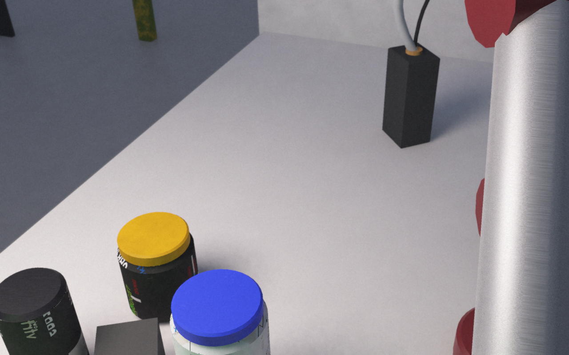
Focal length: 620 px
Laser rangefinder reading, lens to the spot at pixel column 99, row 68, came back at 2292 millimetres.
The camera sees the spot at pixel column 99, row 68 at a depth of 2292 millimetres.
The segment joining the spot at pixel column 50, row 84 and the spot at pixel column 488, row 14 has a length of 2096 millimetres.
